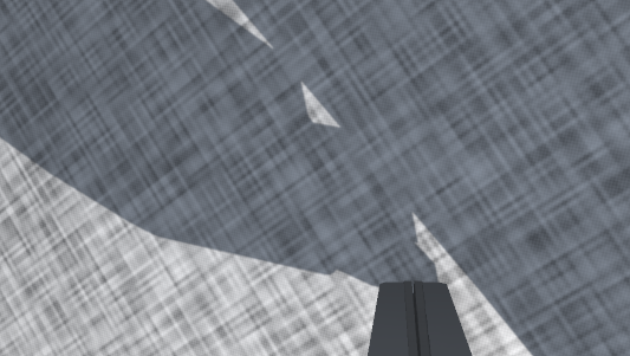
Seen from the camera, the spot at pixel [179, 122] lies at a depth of 16 cm.
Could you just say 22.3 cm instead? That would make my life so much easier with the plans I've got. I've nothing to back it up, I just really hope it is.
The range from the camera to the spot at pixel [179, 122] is 16 cm.
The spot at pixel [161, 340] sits 16 cm from the camera.
